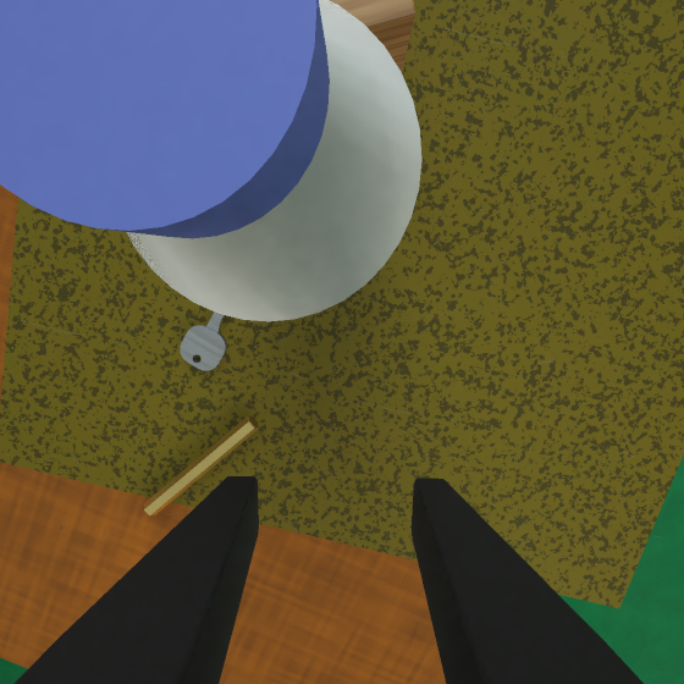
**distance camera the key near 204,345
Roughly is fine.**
20 cm

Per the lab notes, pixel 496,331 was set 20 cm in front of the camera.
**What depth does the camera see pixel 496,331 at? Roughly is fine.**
20 cm

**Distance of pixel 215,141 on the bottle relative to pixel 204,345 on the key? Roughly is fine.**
18 cm

